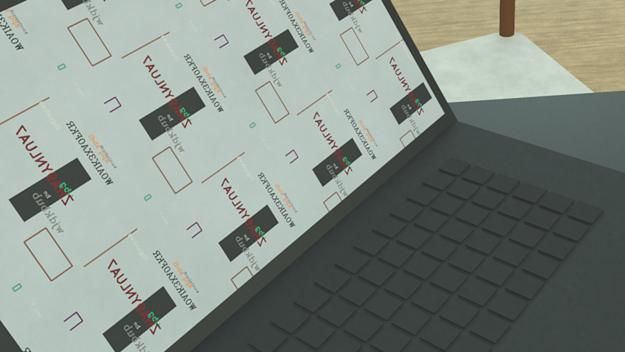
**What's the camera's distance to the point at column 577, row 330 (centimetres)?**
Approx. 39.9 centimetres.

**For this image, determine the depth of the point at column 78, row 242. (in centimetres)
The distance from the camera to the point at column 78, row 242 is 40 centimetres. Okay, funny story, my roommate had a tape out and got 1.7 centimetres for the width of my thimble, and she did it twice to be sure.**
40 centimetres.

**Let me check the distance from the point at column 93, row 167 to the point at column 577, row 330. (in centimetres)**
Approx. 27.3 centimetres.

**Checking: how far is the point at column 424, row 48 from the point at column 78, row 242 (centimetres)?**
Approx. 212.4 centimetres.

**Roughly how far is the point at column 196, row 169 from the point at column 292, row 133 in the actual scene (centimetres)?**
Approx. 7.4 centimetres.

